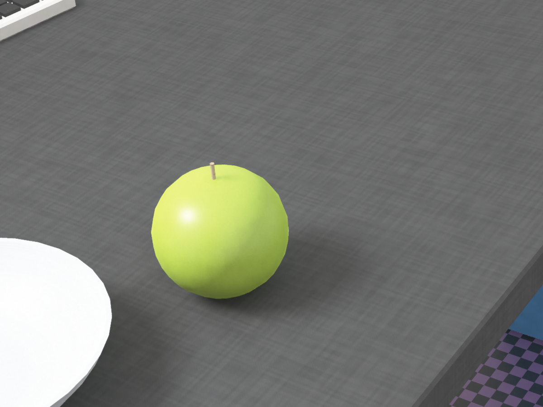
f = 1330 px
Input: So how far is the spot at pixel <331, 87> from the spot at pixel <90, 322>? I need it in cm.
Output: 32.1
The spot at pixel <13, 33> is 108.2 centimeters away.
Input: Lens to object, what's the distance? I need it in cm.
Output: 108.2
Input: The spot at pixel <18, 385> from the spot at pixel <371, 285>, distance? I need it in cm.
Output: 20.9
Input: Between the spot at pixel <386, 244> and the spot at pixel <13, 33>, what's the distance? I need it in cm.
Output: 42.6
